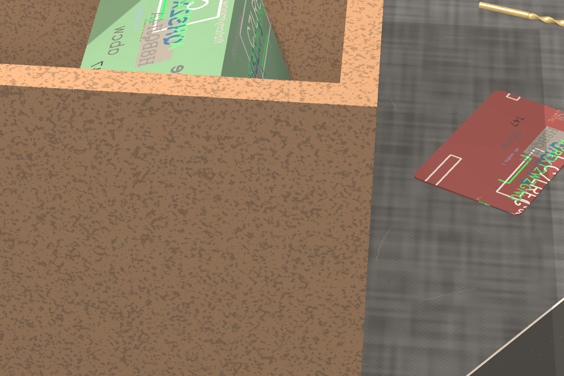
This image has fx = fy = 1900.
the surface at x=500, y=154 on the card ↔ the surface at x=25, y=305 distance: 29 centimetres
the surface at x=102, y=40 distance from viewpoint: 81 centimetres
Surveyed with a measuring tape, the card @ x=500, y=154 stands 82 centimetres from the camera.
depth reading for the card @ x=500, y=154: 82 centimetres
